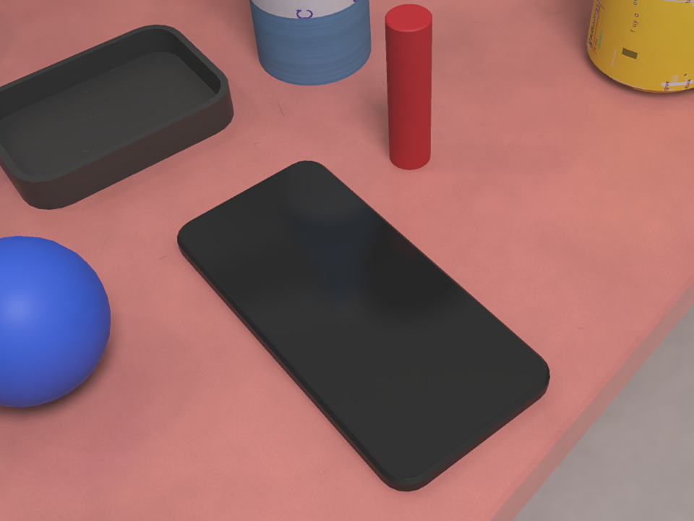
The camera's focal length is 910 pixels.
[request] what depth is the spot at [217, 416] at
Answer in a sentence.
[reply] It's 337 millimeters away.
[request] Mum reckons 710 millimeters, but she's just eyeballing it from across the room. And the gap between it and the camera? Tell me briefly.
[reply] Close to 337 millimeters.
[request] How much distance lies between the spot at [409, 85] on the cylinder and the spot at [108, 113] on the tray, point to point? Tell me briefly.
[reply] Close to 162 millimeters.
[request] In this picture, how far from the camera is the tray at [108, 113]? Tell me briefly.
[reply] About 452 millimeters.
